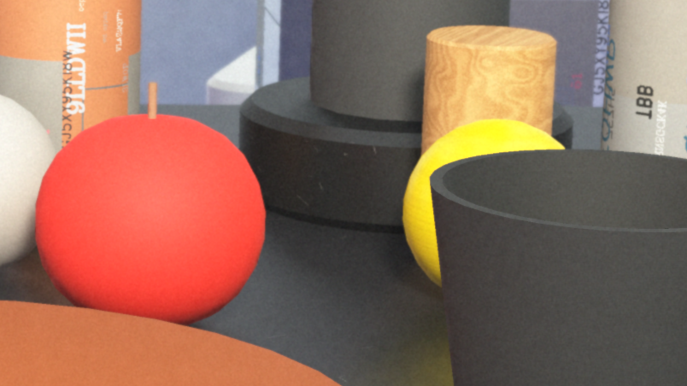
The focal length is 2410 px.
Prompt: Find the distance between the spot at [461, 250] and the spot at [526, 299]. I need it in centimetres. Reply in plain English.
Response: About 2 centimeters, straight-line.

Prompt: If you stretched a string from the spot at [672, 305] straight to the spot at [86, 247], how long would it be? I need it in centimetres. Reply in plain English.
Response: Approximately 20.4 centimeters.

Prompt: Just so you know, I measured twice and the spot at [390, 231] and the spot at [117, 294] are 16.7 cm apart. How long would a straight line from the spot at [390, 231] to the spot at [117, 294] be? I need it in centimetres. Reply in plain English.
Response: It's 16.7 centimeters.

